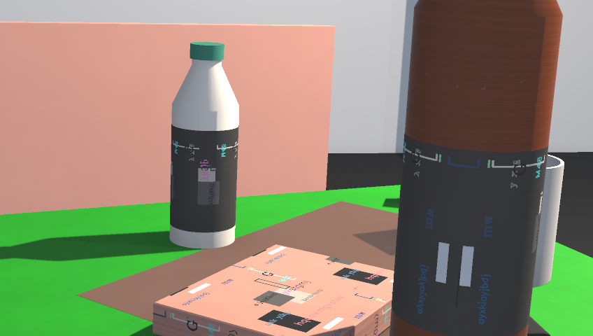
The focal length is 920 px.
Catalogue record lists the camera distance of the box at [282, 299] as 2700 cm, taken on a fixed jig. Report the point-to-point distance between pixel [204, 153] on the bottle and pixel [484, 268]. 32.8 cm
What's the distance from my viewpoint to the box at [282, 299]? I think there's been a mix-up: it looks like 64.8 cm, not 2700 cm.
